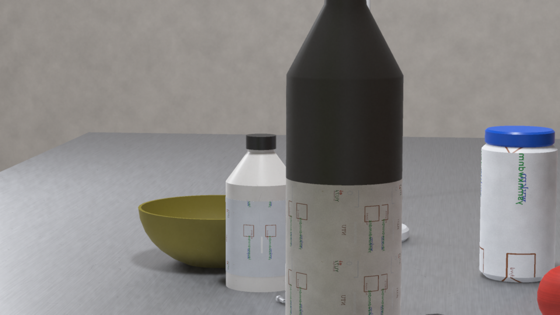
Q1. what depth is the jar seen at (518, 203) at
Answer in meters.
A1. Somewhere near 1.51 metres.

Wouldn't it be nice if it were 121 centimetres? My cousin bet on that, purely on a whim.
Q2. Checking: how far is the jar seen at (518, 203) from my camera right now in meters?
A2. That's 1.51 metres.

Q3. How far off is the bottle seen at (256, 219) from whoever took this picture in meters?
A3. About 1.47 metres from the camera.

